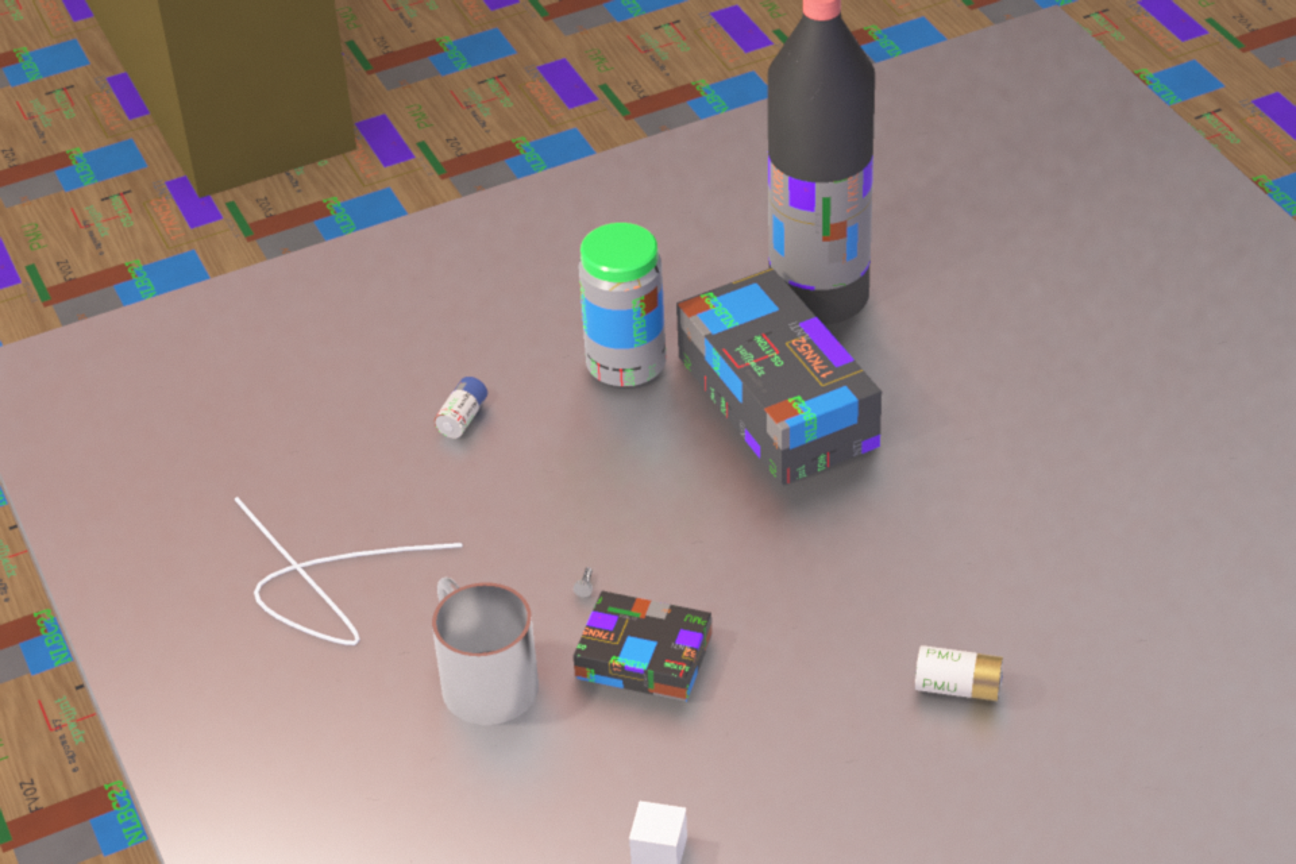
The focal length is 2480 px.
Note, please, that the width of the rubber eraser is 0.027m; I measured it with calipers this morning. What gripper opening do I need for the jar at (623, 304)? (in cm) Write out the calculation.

Distance from the camera ≈ 204.7 cm
Edges: (582, 306), (663, 302)
Apparent size = √((663 − 582)² + (306 − 302)²) = 81 px
Actual size = distance from the camera × apparent size / focal length = 204.7 × 81 / 2480 = 6.7 cm
